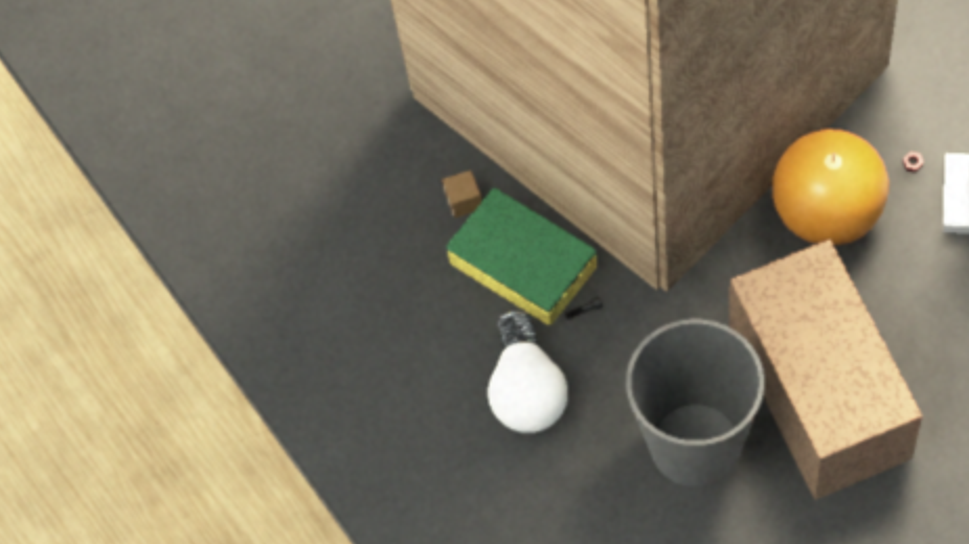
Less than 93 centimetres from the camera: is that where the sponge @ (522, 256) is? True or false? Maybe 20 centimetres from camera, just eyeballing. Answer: false
